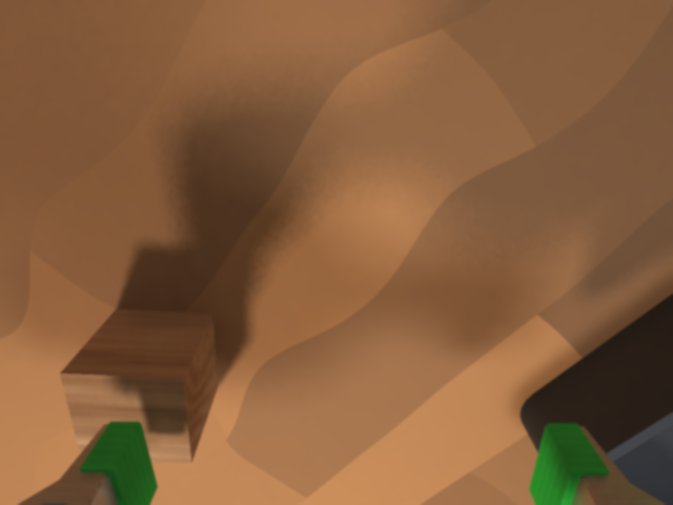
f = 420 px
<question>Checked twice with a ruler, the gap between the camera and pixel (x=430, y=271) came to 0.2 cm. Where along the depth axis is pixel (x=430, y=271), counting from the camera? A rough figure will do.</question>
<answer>About 15 cm, going by the photo. Is 0.2 cm a typo?</answer>
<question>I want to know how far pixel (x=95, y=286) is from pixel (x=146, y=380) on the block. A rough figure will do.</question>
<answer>Around 5 cm, point to point.</answer>
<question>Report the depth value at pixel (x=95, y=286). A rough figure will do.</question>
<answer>About 15 cm from the camera.</answer>
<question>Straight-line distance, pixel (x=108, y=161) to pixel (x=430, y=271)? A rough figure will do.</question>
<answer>They're about 11 cm apart.</answer>
